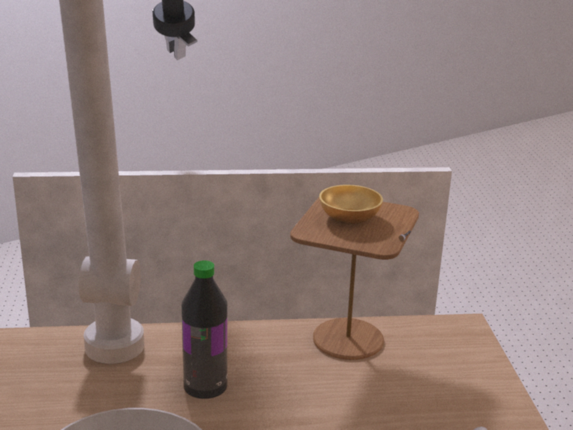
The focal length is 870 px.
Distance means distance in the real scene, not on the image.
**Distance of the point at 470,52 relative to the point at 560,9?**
~703 millimeters

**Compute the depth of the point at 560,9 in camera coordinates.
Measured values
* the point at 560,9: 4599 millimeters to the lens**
4599 millimeters.

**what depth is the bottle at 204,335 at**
Depth: 1169 millimeters.

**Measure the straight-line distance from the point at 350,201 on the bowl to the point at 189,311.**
It comes to 307 millimeters.

